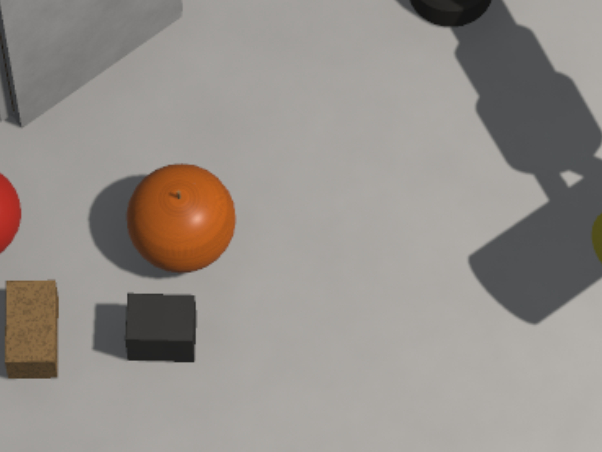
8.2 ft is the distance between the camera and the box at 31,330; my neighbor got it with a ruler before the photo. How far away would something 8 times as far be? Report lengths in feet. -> 65.6
